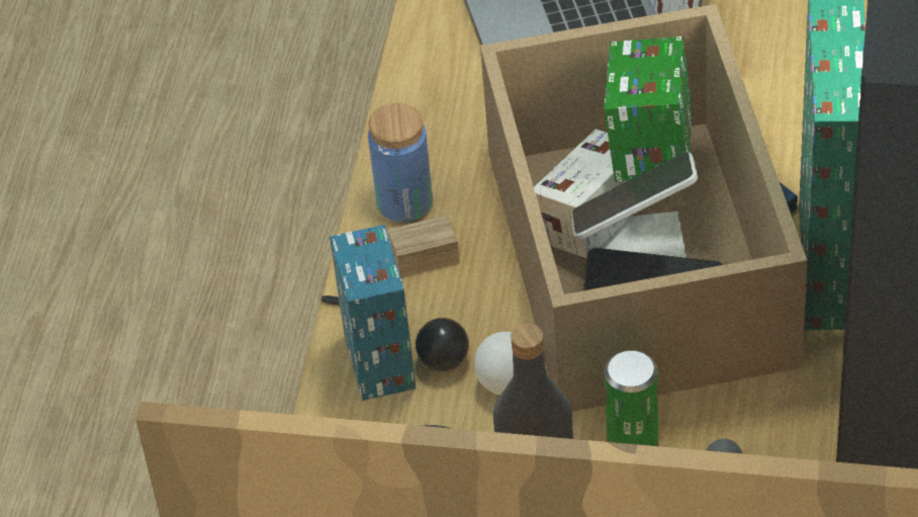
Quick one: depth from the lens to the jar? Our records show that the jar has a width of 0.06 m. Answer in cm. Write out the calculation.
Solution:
Physical span = 6.0 cm (given)
Edges: (372, 165), (428, 159)
Span in pixels = √((428 - 372)² + (165 - 159)²) = 56 px
Focal length ≈ 2860 px
Distance = focal length × physical span / span in pixels = 2860 × 6.0 / 56 = 306.4 cm
